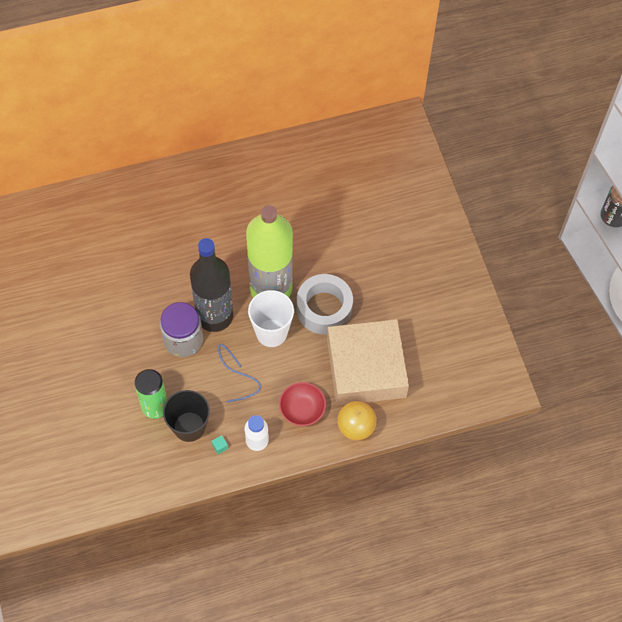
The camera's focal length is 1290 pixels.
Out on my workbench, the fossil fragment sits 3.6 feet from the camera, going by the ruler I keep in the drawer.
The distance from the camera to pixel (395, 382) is 8 feet.
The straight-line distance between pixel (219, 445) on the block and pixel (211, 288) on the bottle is 1 foot.
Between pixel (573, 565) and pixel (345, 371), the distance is 3 feet.
